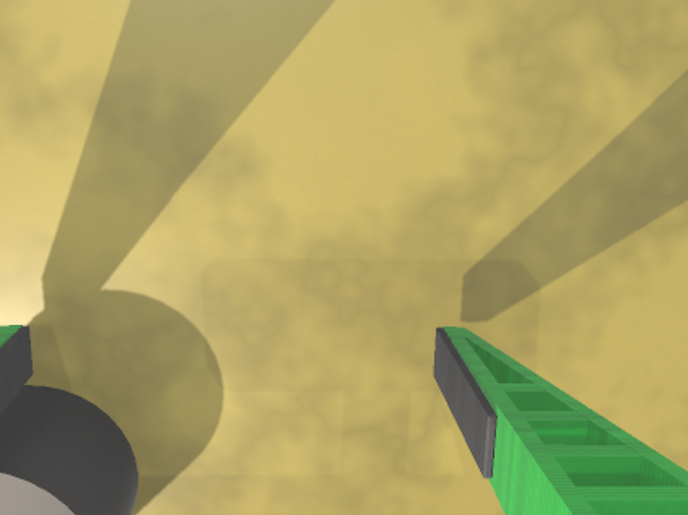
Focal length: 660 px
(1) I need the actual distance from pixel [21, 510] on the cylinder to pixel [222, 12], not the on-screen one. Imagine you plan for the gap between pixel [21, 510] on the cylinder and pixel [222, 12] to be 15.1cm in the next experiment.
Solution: 10.3cm
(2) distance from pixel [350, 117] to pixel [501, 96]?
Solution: 3.2cm
